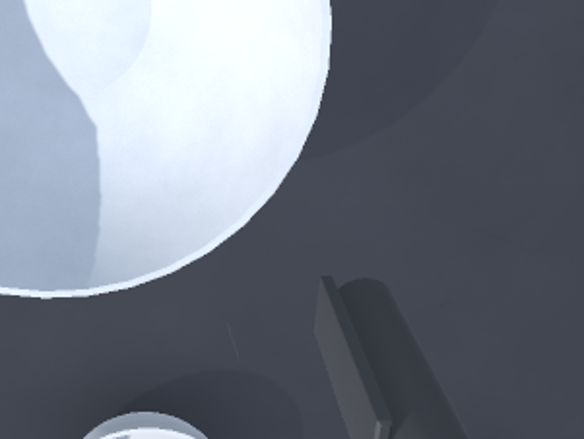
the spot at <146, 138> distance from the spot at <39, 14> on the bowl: 2.7 inches
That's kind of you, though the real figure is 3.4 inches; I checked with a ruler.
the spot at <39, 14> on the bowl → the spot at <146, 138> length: 3.4 inches
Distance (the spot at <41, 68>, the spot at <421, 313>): 11.4 inches
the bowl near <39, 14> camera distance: 14.1 inches
